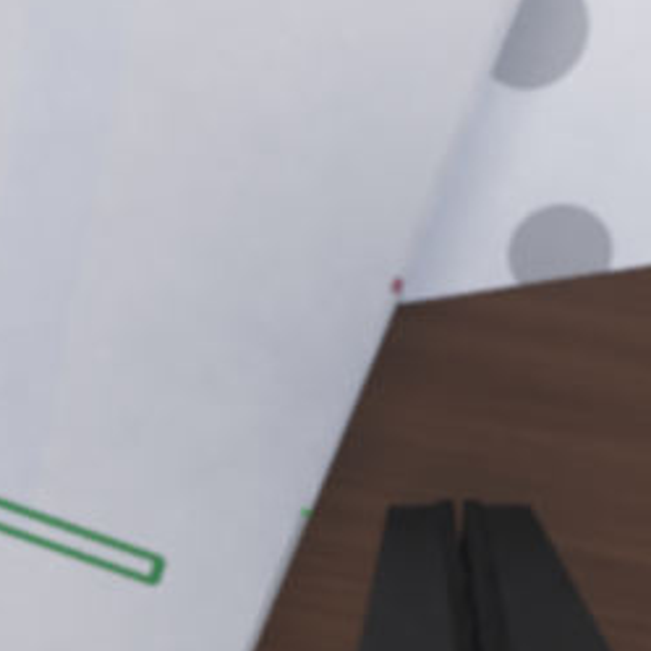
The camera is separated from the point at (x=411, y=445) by 5 inches.
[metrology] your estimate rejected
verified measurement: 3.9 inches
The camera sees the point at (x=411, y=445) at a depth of 3.9 inches.
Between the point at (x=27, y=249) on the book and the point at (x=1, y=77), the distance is 0.5 inches.
